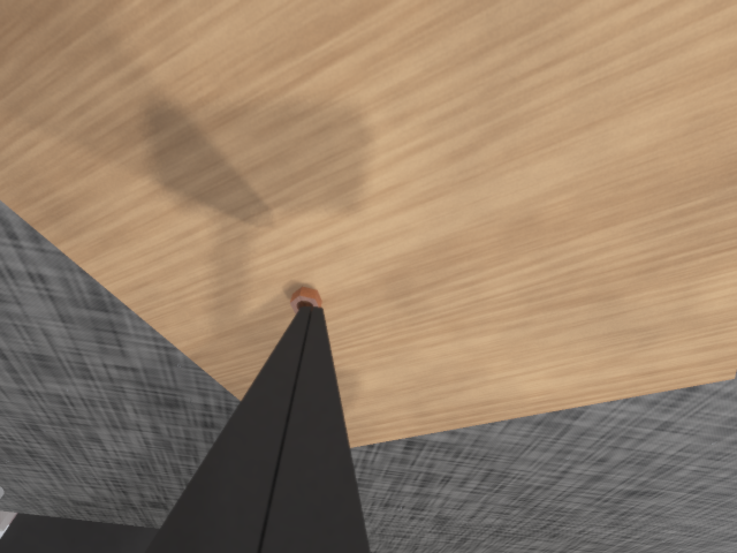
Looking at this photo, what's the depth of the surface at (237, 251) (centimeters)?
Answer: 16.7cm
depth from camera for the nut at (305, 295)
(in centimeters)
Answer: 17.5cm
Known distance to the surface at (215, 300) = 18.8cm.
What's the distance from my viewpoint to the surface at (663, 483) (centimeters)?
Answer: 29.6cm
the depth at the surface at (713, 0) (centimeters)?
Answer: 10.4cm
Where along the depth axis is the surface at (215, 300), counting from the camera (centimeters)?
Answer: 18.8cm
